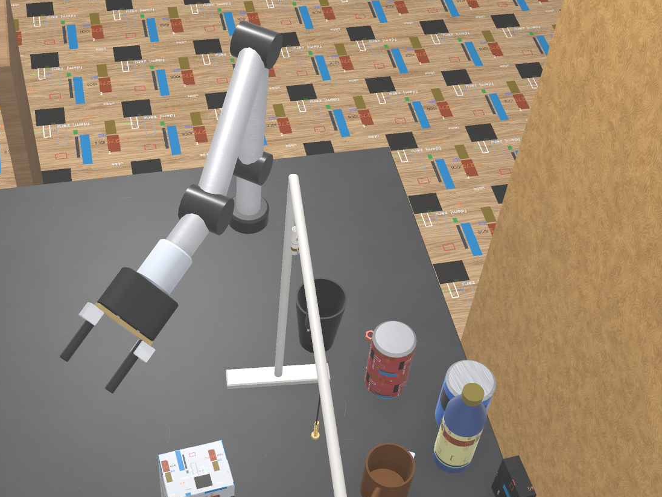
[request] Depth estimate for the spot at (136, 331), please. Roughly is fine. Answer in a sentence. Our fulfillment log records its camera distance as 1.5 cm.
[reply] 1.5 cm can't be right. It looks like about 1.5 m.
